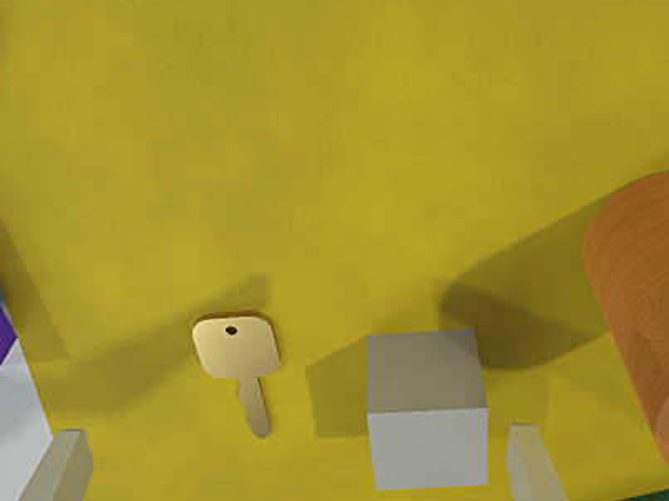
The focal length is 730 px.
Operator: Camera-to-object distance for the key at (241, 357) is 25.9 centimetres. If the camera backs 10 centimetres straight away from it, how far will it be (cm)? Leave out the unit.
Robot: 35.9
